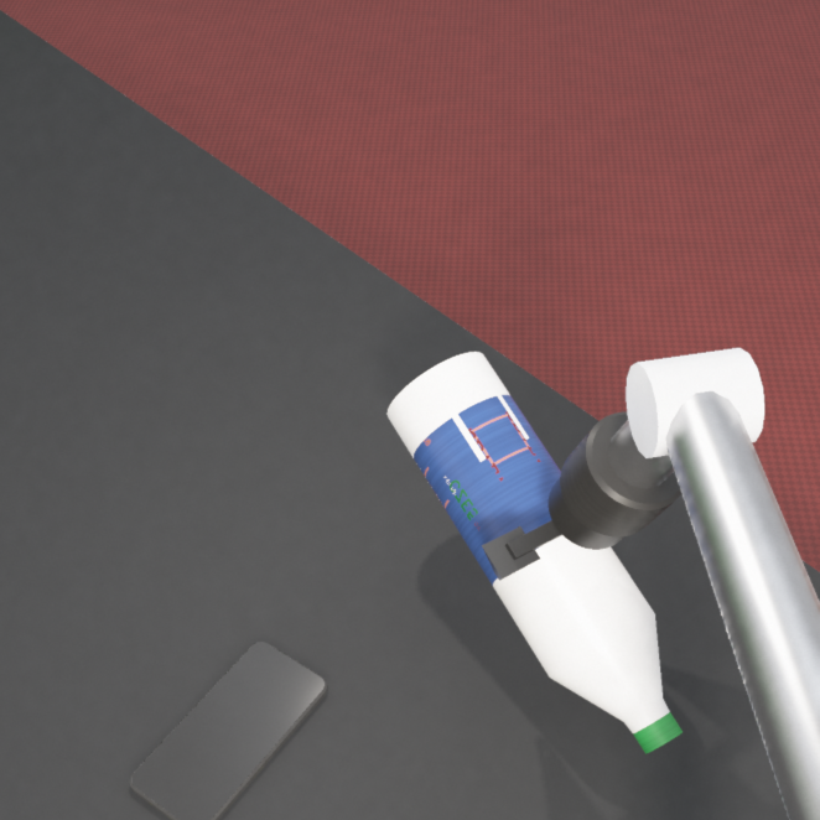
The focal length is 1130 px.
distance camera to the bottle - 786 millimeters
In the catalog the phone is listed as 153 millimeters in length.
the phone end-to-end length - 153 millimeters
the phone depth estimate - 843 millimeters
